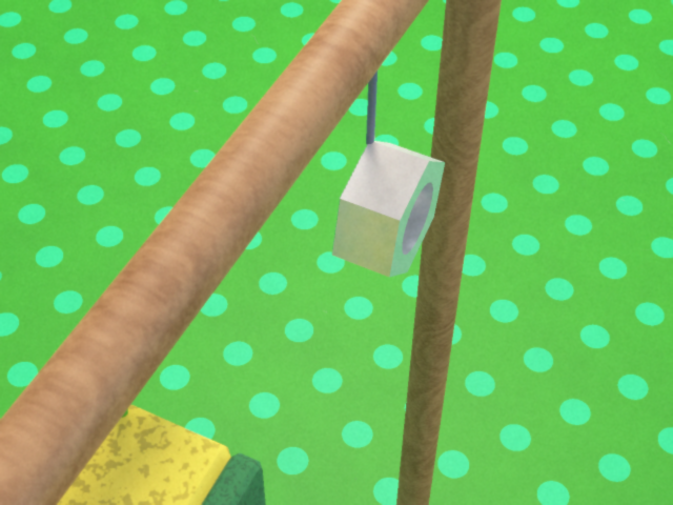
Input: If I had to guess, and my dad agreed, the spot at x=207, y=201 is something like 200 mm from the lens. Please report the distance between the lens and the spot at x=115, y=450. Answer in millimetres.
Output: 221 mm
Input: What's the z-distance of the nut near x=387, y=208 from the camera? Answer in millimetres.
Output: 298 mm
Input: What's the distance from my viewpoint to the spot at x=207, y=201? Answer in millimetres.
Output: 226 mm
